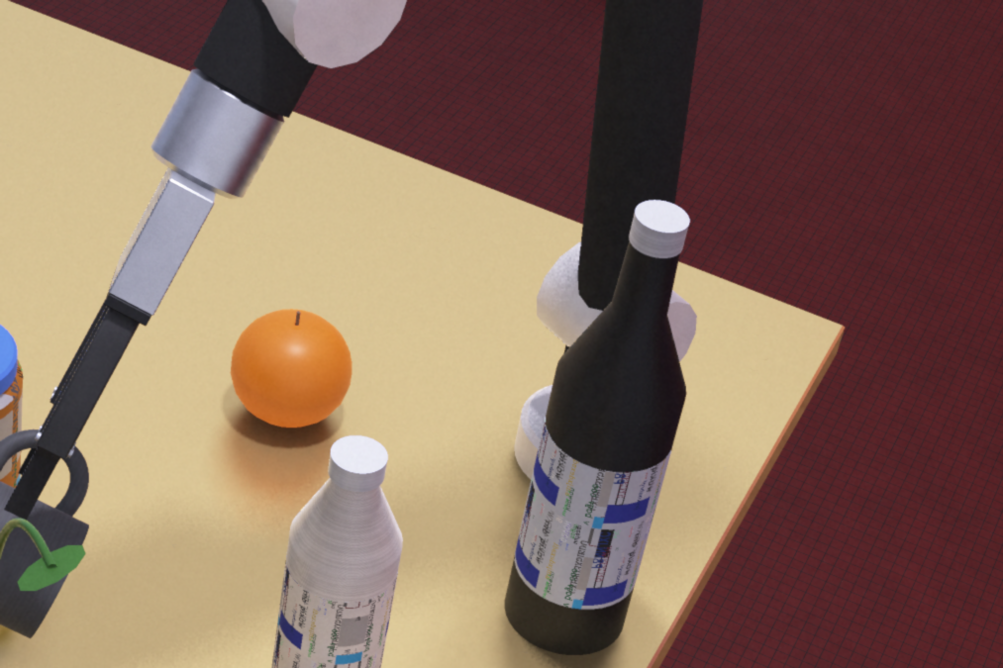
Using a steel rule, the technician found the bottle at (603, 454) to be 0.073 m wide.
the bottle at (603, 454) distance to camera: 1.244 m
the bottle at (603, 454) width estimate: 0.073 m
